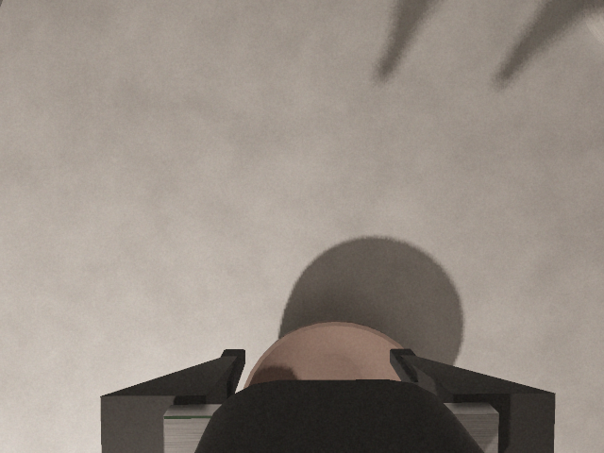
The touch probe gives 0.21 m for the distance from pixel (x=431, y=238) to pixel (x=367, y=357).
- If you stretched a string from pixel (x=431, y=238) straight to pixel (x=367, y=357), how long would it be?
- 0.21 m
